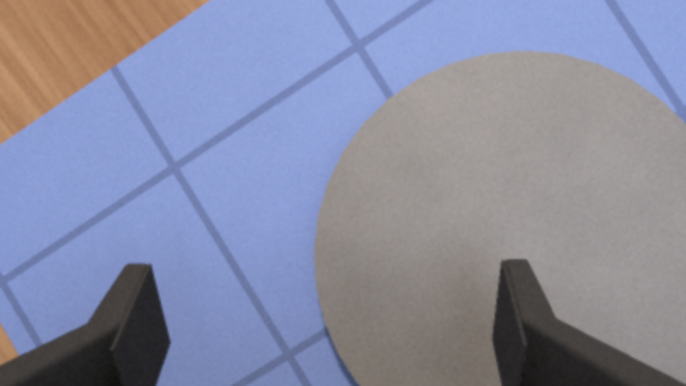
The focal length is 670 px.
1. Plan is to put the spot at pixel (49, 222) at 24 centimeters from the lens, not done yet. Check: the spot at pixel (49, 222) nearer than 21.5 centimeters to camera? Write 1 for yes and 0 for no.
1
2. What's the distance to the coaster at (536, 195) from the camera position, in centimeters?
15.7
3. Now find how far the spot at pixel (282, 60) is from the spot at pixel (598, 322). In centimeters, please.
10
